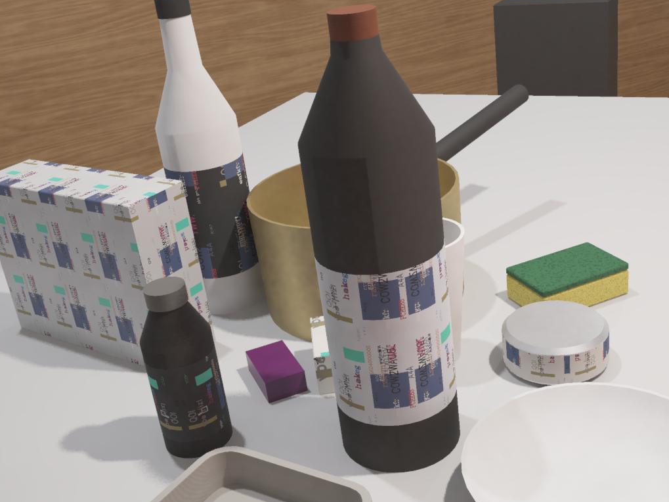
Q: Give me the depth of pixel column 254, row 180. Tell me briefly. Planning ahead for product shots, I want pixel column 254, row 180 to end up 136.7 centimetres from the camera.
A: Depth: 122 centimetres.
